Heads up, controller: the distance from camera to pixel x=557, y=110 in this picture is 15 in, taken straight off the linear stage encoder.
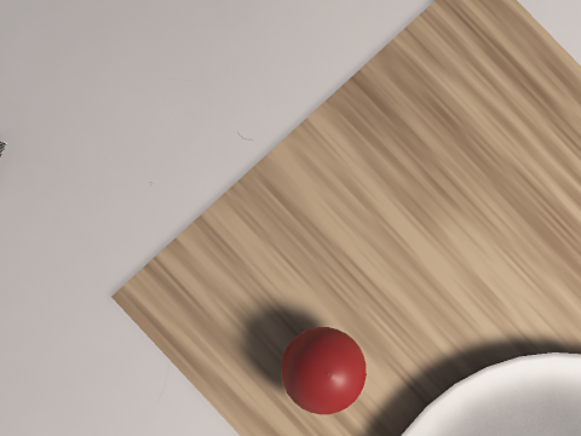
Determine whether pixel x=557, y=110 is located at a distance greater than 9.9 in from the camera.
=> Yes.
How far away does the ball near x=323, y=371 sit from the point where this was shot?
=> 12.2 in.
